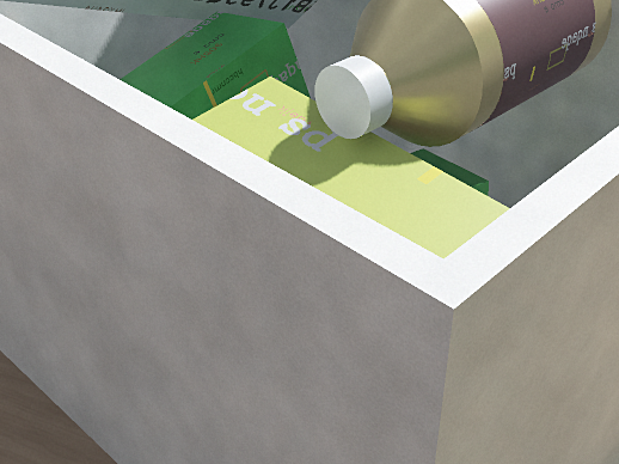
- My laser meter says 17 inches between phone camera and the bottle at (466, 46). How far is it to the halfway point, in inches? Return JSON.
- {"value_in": 8.5}
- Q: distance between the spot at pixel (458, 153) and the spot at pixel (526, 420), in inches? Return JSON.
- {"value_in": 16.4}
